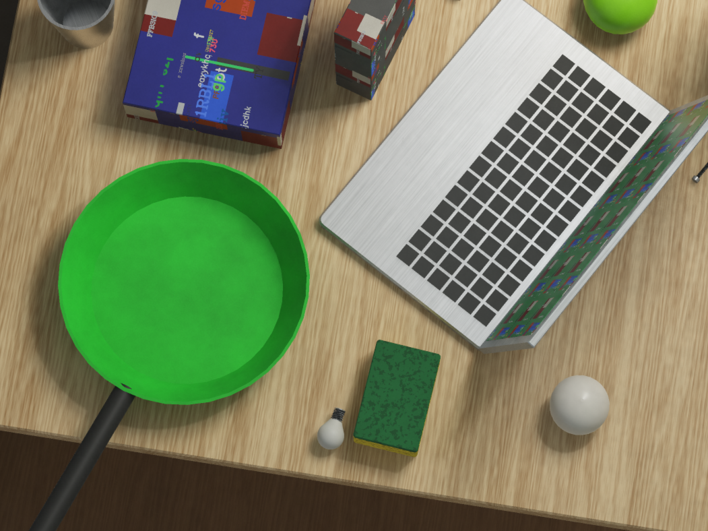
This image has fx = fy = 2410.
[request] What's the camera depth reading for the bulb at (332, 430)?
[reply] The bulb at (332, 430) is at a depth of 2.29 metres.
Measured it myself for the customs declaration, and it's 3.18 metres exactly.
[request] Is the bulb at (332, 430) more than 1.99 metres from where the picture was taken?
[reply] Yes.
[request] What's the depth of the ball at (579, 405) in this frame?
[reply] The depth of the ball at (579, 405) is 3.14 metres.
